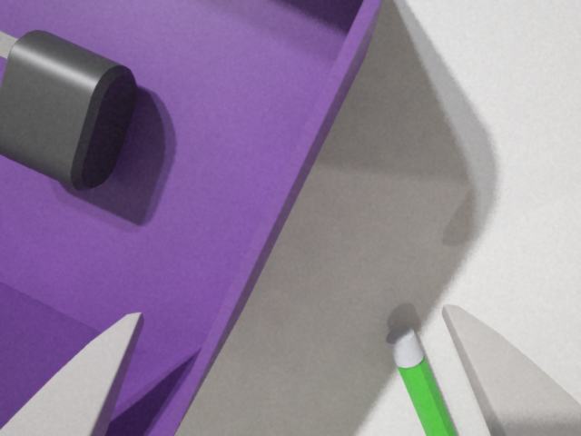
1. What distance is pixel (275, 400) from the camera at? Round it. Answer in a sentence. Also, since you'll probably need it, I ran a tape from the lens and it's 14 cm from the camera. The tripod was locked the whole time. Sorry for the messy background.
The stated value is 14 cm.
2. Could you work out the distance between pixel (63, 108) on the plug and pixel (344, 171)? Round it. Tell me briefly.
8 cm
